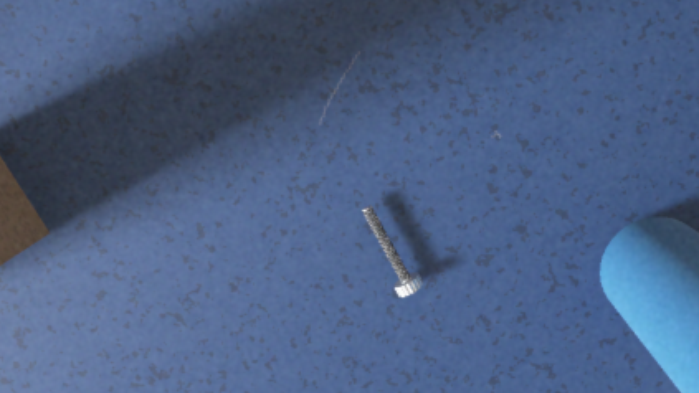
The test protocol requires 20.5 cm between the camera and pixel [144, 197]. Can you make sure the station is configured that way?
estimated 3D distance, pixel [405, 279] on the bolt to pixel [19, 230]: 9.4 cm
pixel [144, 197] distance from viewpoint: 19.9 cm
